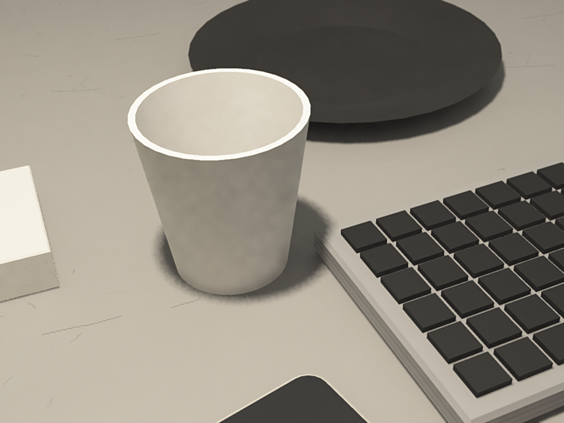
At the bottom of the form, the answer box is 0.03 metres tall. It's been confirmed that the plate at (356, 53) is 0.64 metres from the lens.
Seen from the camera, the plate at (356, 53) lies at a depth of 0.64 metres.
